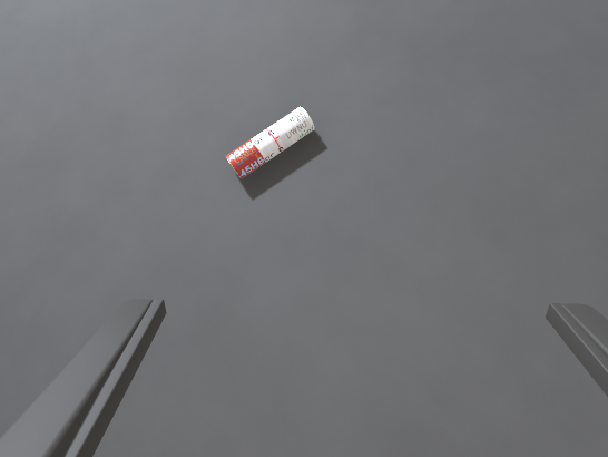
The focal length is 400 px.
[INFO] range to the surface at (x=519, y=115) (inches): 11.3
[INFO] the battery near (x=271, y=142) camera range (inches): 11.7
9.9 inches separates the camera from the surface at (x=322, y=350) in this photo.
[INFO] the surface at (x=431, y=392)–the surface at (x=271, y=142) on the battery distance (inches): 7.8
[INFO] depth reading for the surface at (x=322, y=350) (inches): 9.9
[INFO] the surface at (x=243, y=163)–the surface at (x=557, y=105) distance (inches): 9.2
